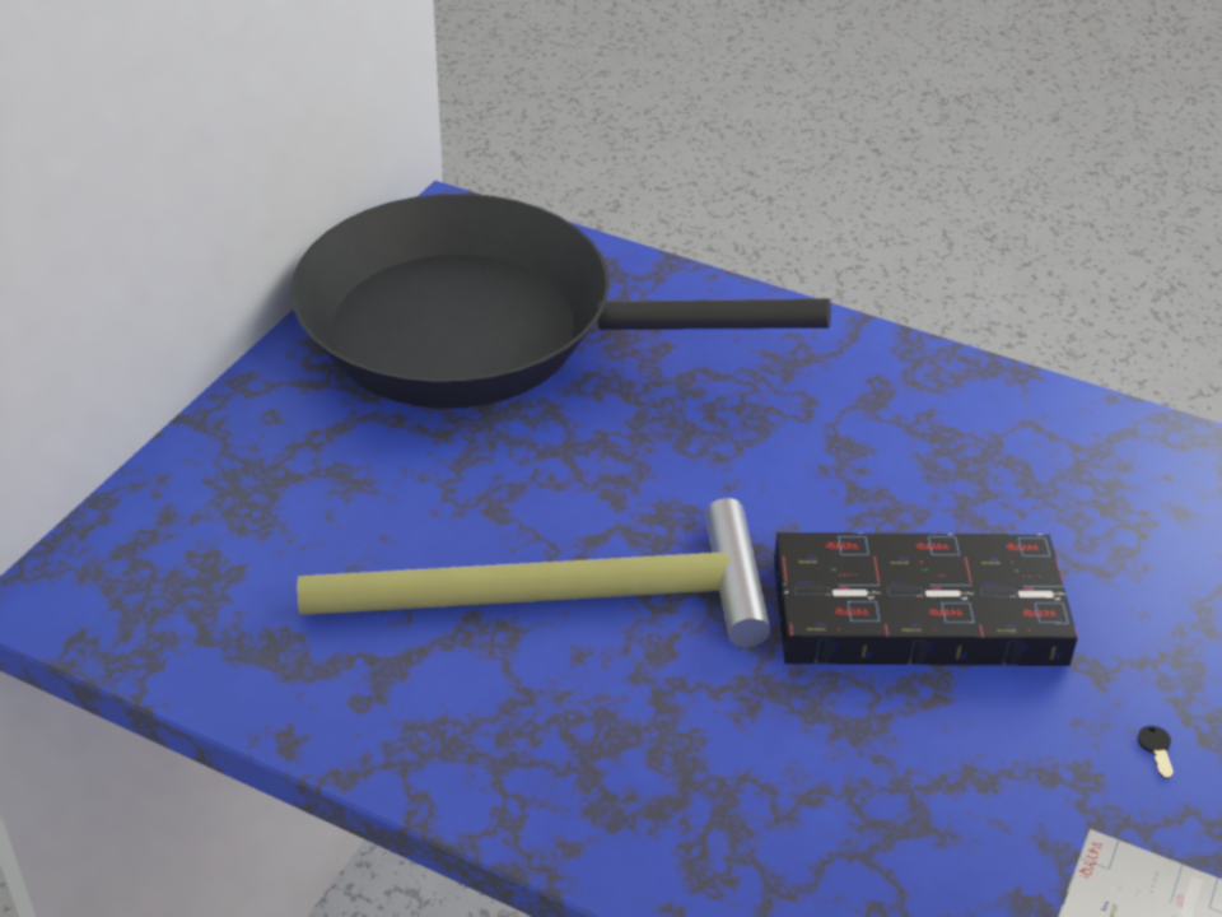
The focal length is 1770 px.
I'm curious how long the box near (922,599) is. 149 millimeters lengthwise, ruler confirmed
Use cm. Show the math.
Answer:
Actual size ≈ 14.9 cm (as stated)
So the length is 14.9 cm.
